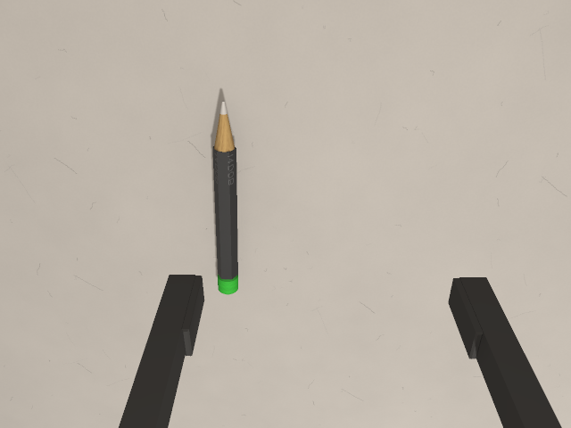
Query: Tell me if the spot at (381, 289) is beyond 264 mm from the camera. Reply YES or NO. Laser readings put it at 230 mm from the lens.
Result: NO
